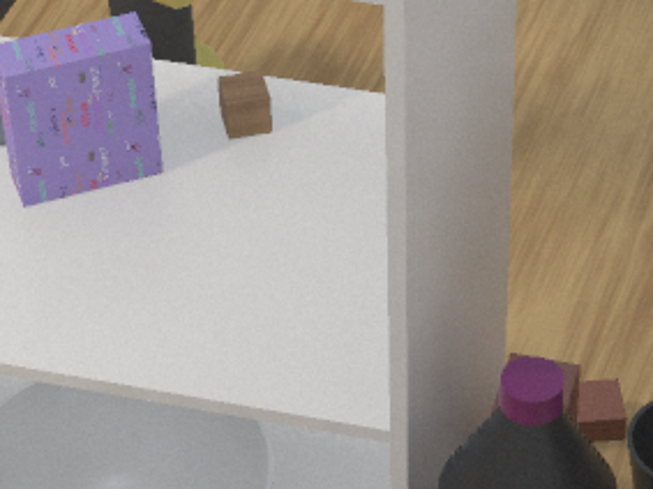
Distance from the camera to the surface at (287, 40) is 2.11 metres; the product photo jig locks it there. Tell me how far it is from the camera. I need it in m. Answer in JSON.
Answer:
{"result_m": 2.11}
